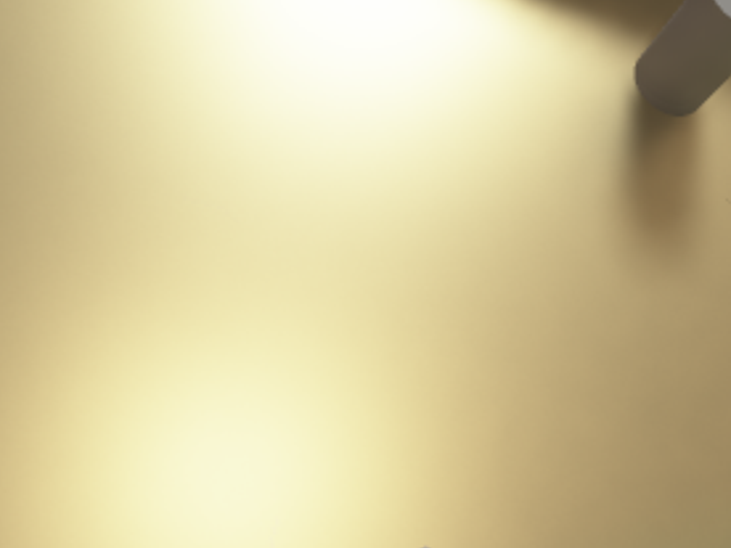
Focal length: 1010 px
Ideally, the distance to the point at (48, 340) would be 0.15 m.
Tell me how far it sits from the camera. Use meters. 0.146
